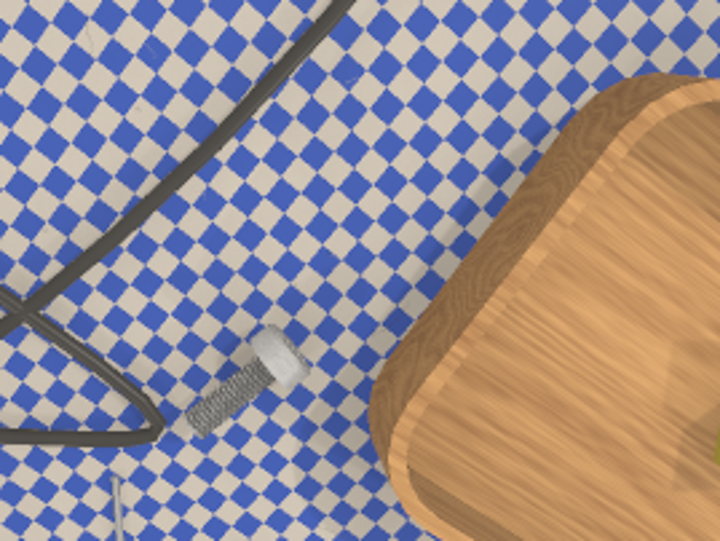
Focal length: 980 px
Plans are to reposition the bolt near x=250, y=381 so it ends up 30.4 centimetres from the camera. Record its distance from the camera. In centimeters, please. approx. 33.7 centimeters
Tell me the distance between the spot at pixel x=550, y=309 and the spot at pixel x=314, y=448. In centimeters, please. approx. 9.9 centimeters
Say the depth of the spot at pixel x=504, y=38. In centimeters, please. approx. 34.1 centimeters
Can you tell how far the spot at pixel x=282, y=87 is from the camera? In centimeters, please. approx. 33.2 centimeters
